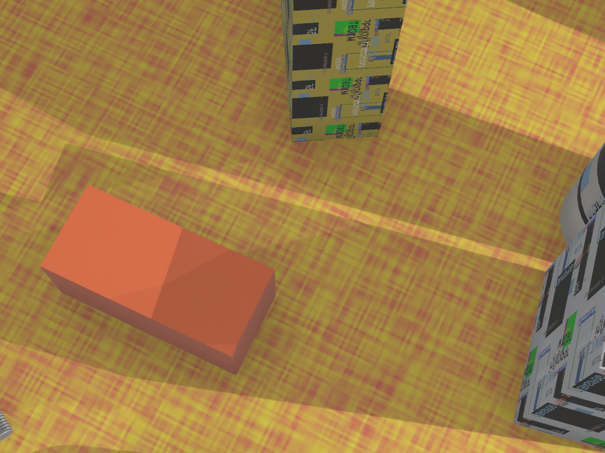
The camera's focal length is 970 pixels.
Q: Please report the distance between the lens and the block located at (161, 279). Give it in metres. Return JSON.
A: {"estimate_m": 0.556}
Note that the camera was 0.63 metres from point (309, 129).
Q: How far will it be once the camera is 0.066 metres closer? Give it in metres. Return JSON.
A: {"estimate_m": 0.564}
